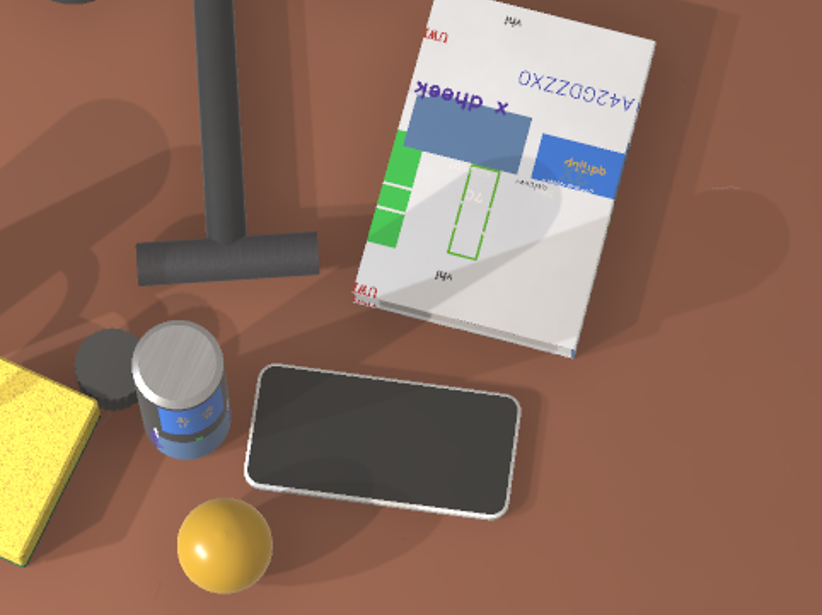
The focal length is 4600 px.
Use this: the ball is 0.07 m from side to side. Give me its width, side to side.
0.07 m wide.
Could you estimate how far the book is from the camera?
3.56 m.
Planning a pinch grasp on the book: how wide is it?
0.18 m
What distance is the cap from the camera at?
3.5 m from the camera.
